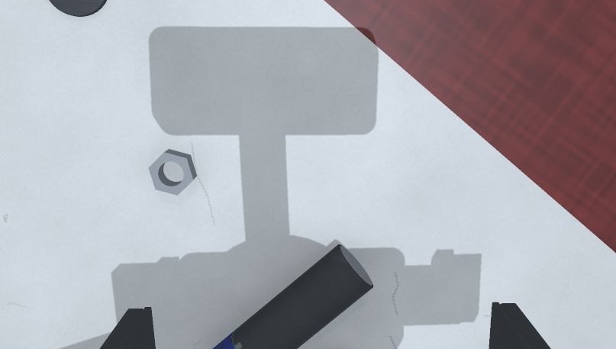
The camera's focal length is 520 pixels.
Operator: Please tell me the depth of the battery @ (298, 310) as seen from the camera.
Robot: 16.7 cm
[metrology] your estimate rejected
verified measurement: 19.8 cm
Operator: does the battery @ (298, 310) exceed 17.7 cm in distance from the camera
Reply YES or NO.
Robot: YES
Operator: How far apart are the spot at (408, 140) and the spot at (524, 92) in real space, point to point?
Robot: 4.9 cm
